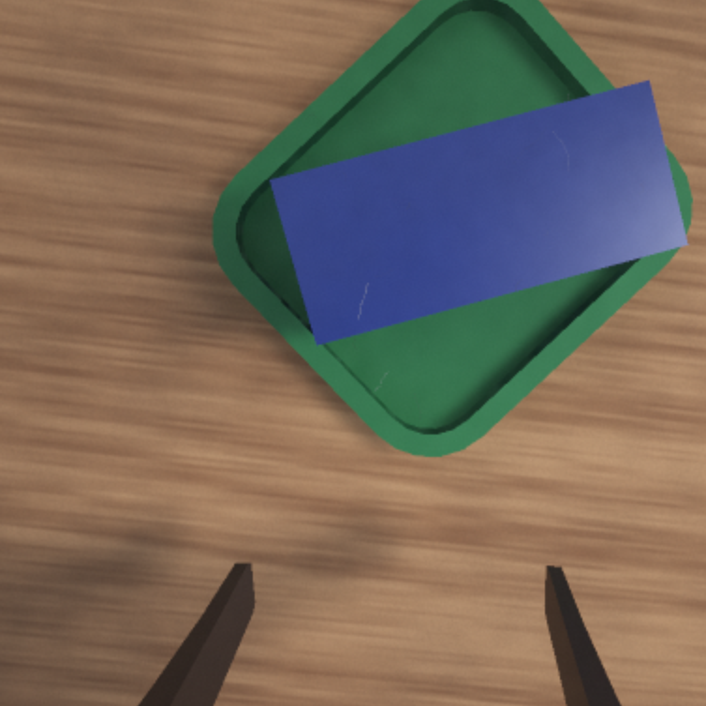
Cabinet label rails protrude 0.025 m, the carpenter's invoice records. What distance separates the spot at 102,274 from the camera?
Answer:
0.166 m
